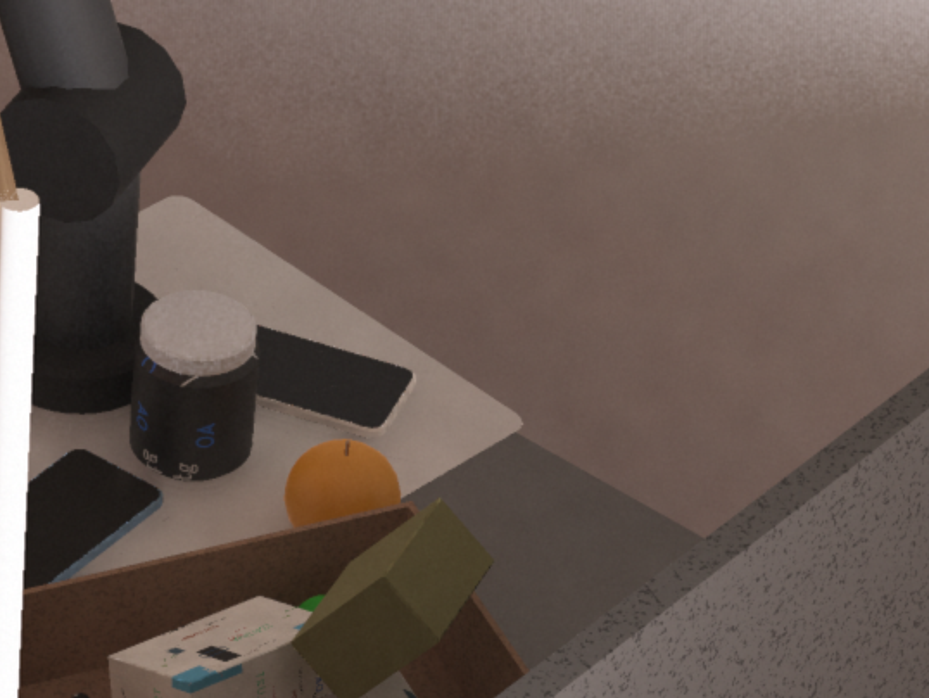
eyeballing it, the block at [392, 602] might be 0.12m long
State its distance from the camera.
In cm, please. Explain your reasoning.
Physical span: about 12.6 cm
Opposite edges: (314, 671), (472, 534)
Span in pixels = sqrt((472 - 314)^2 + (671 - 534)^2) = 209 px
Focal length: about 5440 px
Depth = focal length * physical span / span in pixels = 5440 * 12.6 / 209 = 328.0 cm
